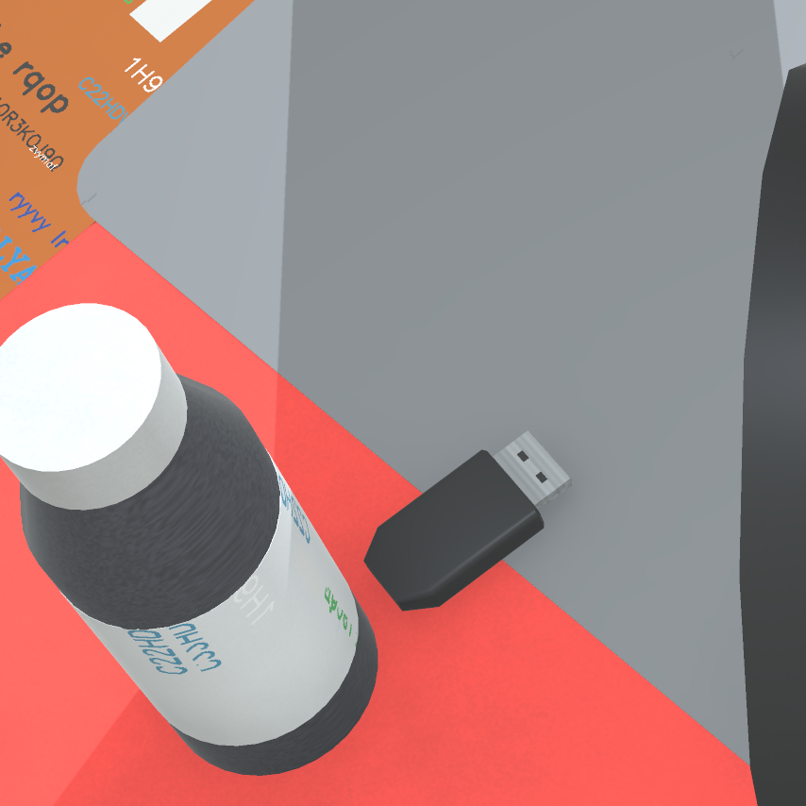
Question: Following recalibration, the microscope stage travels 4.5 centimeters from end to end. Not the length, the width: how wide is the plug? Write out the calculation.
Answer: Depth ≈ 50.8 cm
Opposite edges: (438, 481), (498, 562)
Size in the image = √((498 - 438)² + (562 - 481)²) = 101 px
Focal length ≈ 2670 px
Actual size = depth × size in the image / focal length = 50.8 × 101 / 2670 = 1.9 cm
